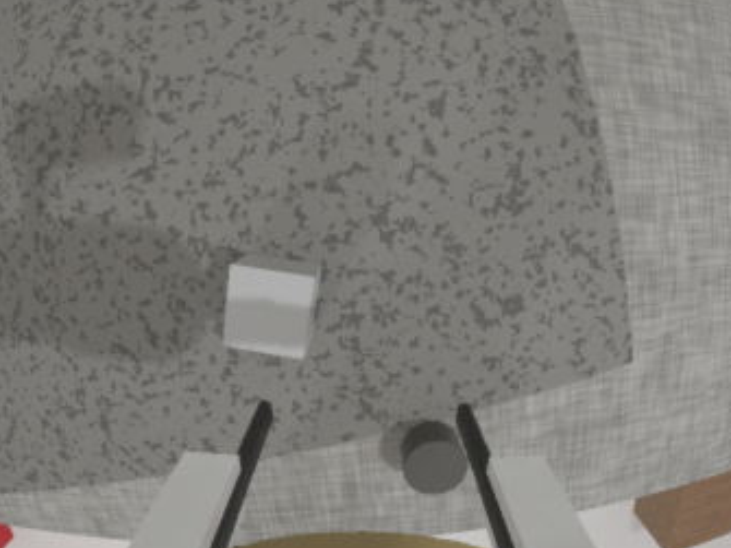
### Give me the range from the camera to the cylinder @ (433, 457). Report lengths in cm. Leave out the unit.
25.3

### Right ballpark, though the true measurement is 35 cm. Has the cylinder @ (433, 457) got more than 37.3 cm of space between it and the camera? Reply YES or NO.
NO

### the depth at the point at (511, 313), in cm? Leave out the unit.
36.8

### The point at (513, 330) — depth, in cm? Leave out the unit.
37

